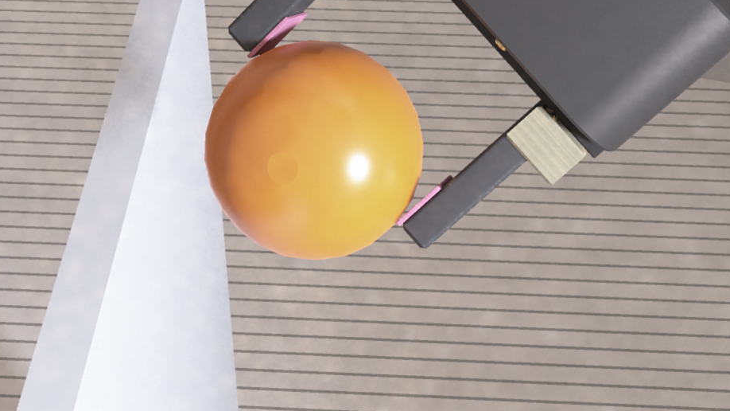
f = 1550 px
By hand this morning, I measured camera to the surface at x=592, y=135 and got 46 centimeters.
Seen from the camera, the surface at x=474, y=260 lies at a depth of 171 centimeters.
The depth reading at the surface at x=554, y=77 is 46 centimeters.
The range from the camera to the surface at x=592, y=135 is 46 centimeters.
